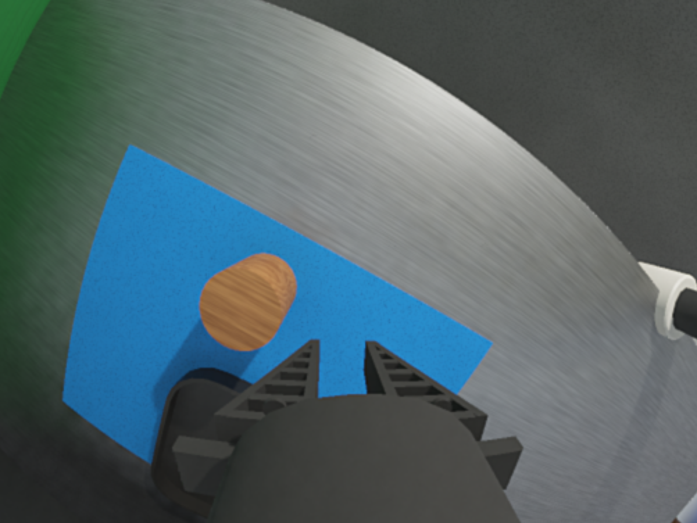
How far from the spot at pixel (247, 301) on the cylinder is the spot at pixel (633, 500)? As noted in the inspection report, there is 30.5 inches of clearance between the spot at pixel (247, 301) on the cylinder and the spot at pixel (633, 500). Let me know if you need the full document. 30.5 inches
